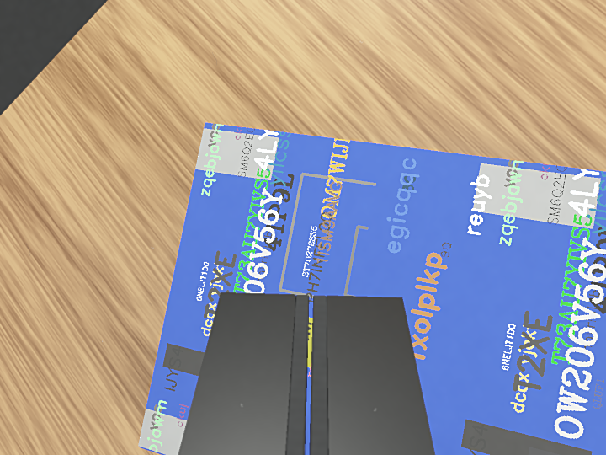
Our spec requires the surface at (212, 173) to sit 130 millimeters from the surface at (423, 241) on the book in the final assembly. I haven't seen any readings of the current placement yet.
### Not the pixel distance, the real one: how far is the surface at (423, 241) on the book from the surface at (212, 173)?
99 millimeters

